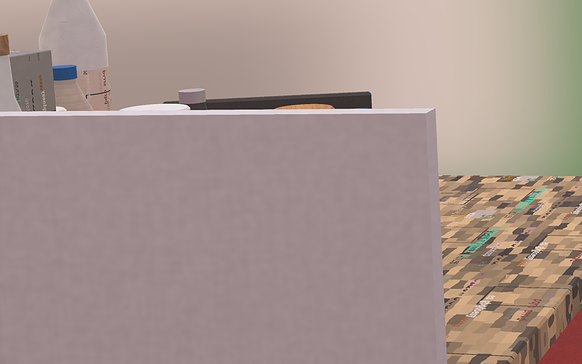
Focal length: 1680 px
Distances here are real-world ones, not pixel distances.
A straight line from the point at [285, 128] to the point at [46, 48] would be 0.93 m long.
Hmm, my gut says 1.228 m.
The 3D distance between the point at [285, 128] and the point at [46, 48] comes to 0.93 m.
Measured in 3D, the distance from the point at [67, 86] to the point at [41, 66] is 0.202 m.
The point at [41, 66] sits 1.585 m from the camera.
